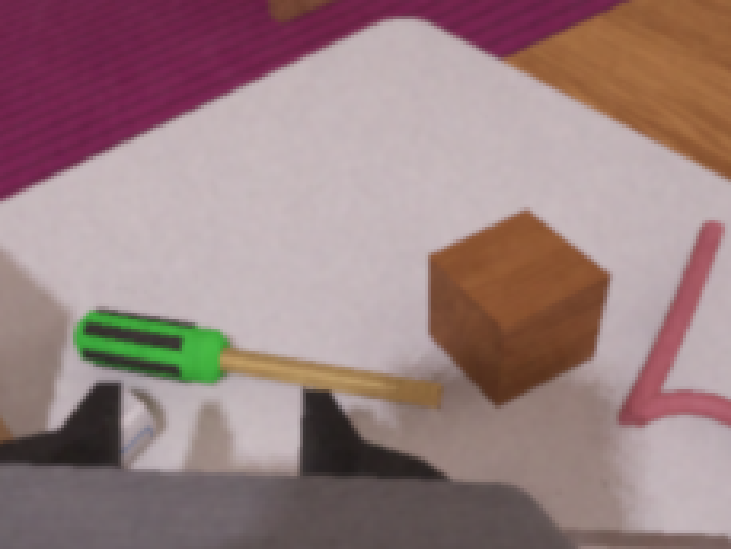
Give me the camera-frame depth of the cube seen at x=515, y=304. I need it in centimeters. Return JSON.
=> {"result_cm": 21.4}
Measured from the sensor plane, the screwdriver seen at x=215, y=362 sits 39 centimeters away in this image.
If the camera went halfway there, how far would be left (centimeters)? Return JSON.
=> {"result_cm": 19.5}
